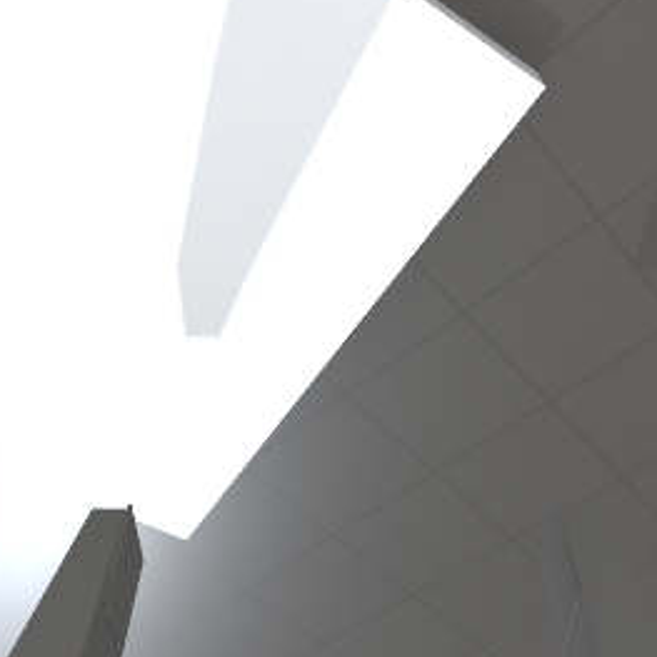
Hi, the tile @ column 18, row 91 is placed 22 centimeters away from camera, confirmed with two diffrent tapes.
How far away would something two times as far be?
44 centimeters
